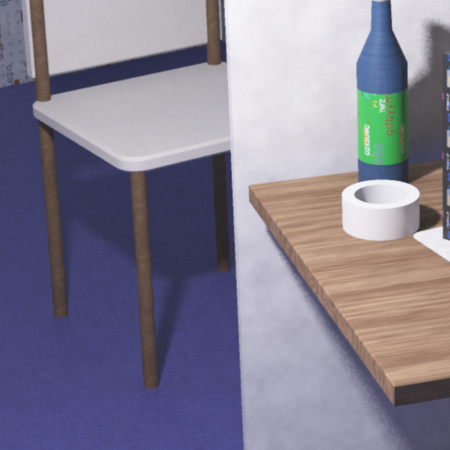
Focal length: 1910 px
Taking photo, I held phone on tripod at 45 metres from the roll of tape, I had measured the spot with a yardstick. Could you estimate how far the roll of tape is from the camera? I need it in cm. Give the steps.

45 metres can't be right, so I'll go by the picture.
Real span ≈ 10.7 cm
Endpoints: (342, 210), (419, 210)
Span in the image = 419 − 342 = 77 px
Distance from the camera = focal length × real span ÷ span in the image = 1910 × 10.7 ÷ 77 = 265.4 cm
